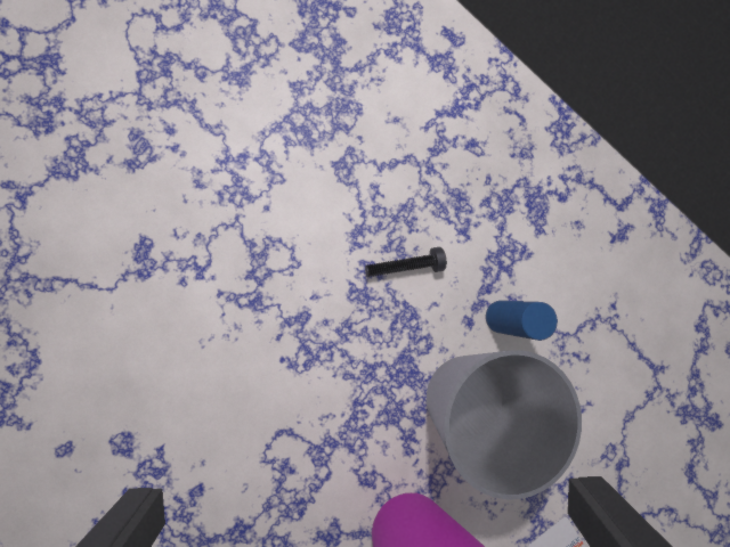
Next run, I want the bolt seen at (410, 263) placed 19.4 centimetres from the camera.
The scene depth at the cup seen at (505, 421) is 37.2 centimetres.
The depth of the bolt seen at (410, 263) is 36.5 centimetres.
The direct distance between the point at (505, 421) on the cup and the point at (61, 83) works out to 40.3 centimetres.
